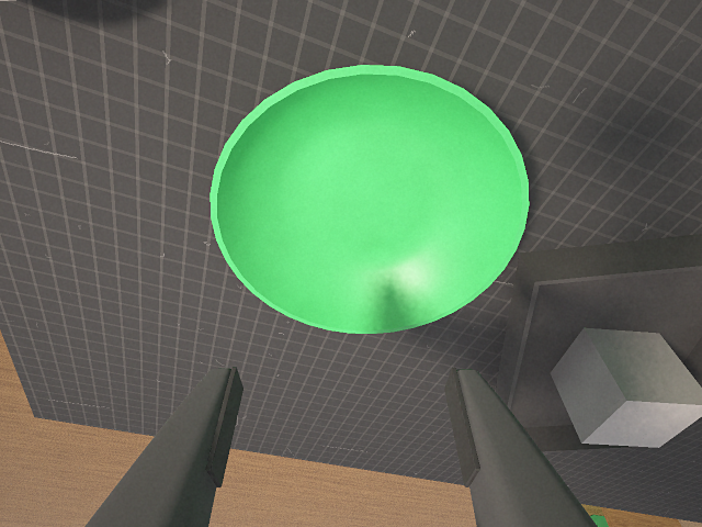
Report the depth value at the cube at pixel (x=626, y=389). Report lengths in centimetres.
Approximately 23.3 centimeters
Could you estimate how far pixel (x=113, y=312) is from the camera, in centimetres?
Approximately 27 centimeters
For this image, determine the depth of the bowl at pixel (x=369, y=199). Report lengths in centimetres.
Approximately 20.4 centimeters
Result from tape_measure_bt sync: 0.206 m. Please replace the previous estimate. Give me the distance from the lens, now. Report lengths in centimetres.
20.6 centimeters
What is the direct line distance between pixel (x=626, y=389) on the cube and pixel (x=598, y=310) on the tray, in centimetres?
Approximately 5.3 centimeters
